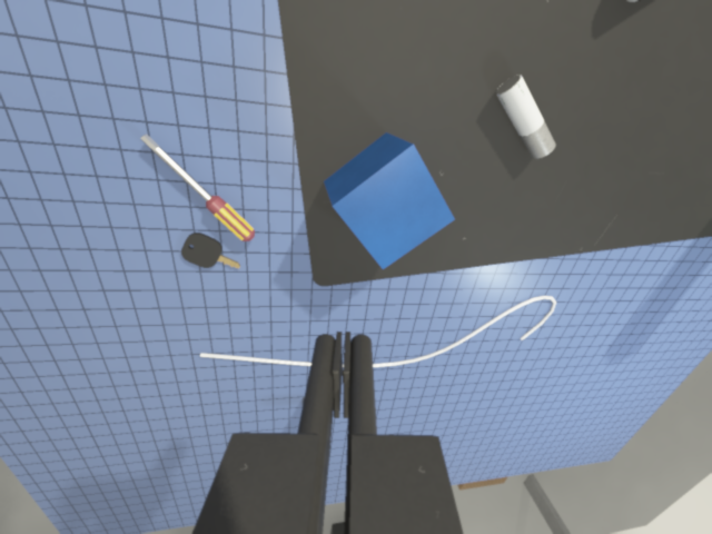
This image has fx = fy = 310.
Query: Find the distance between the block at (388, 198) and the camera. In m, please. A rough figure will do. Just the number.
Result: 0.19
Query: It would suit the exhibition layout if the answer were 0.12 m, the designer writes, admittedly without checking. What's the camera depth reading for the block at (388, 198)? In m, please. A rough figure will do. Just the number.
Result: 0.19
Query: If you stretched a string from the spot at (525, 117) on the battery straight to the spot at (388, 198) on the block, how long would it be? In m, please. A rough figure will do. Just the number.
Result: 0.13
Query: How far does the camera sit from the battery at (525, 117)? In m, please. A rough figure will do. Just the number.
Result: 0.23
